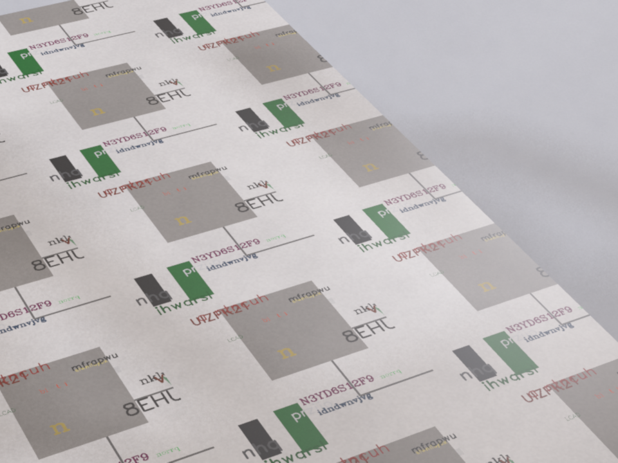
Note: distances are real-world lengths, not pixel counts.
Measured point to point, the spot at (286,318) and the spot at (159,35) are 12.2 cm apart.
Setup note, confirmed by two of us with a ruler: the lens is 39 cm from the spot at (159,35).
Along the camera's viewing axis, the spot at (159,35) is 39 cm out.
